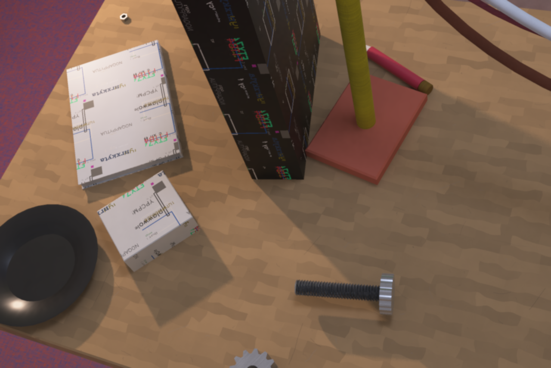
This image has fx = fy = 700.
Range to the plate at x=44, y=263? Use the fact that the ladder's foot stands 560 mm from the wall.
About 768 mm from the camera.

